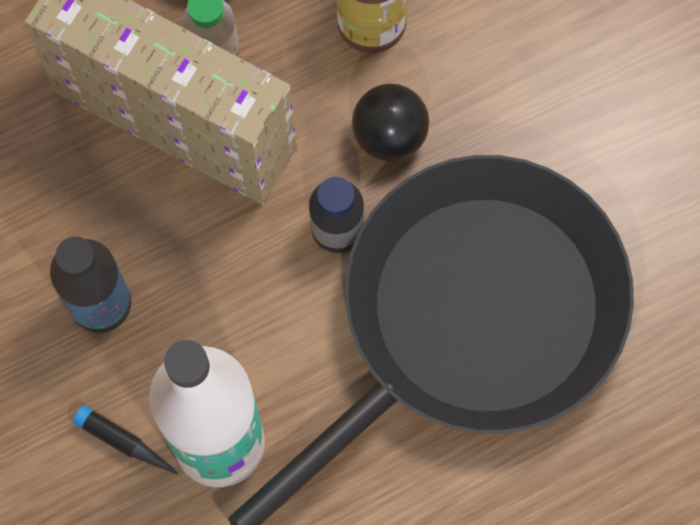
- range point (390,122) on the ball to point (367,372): 0.21m
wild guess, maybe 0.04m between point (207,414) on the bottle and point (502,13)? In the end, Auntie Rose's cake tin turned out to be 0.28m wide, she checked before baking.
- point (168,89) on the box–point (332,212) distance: 0.17m
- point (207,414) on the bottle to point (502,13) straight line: 0.52m
